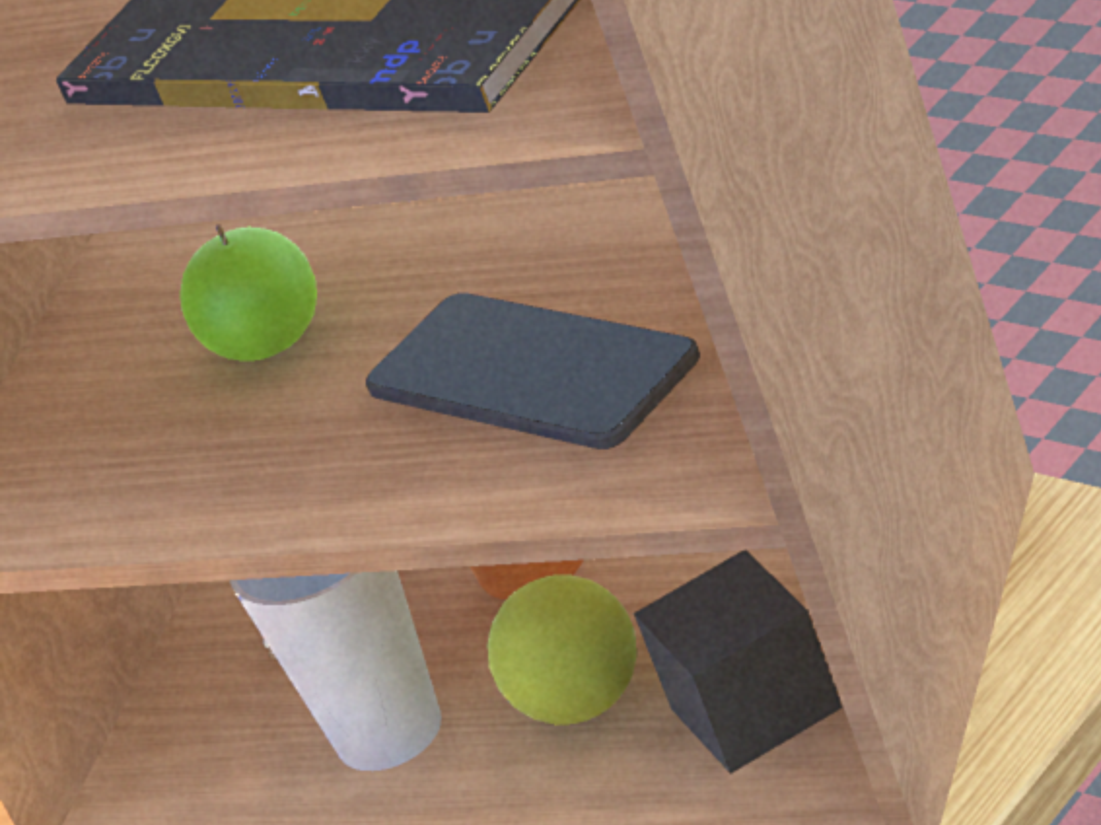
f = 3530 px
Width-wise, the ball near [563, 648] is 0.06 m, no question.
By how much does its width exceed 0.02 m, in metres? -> 0.04 m
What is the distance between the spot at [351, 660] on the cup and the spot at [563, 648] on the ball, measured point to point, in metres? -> 0.09 m
